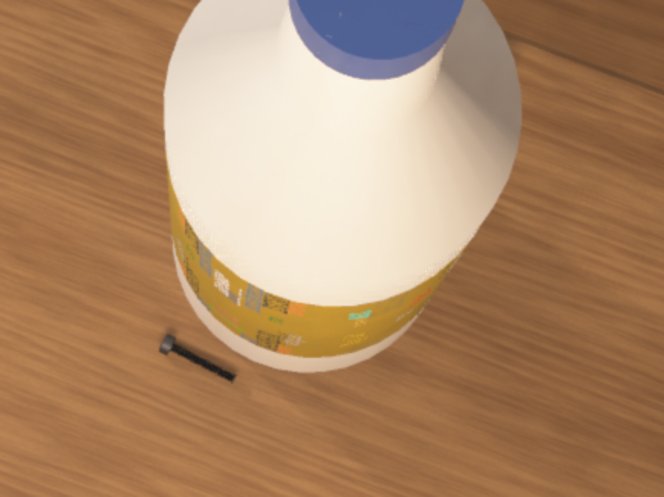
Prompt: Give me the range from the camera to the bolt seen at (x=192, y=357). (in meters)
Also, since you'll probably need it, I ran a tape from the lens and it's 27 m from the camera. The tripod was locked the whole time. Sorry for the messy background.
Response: 27 m can't be right. It looks like about 0.73 m.

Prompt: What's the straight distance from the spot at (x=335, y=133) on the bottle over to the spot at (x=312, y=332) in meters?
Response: 0.14 m.

